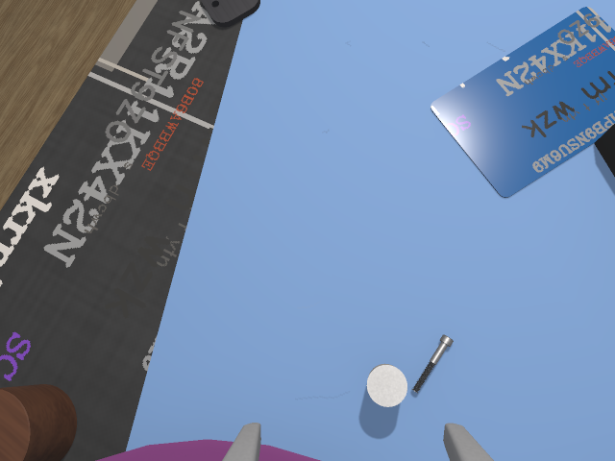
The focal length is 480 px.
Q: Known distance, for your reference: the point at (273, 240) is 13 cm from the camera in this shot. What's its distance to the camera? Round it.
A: 13 cm from the camera.
